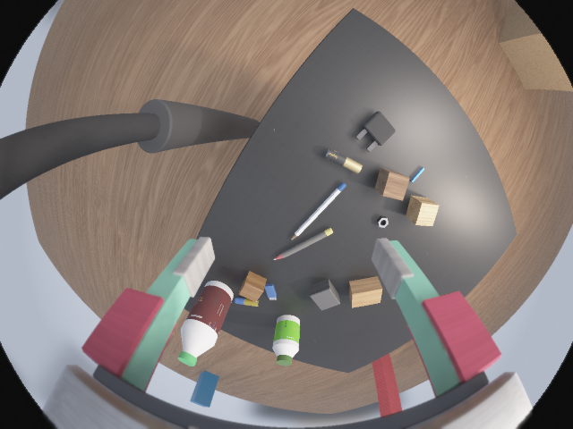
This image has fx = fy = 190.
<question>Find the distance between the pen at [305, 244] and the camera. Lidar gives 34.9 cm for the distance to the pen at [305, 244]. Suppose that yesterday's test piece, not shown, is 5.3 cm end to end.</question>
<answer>34.9 cm, as you mentioned.</answer>
